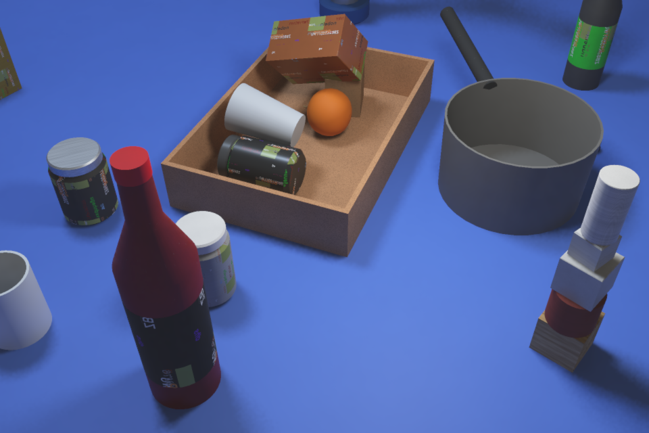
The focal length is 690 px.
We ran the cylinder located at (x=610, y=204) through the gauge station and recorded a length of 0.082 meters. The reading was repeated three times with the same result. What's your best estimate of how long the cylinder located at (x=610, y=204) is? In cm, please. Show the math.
True span ≈ 8.2 cm, as given
So the length is 8.2 cm.
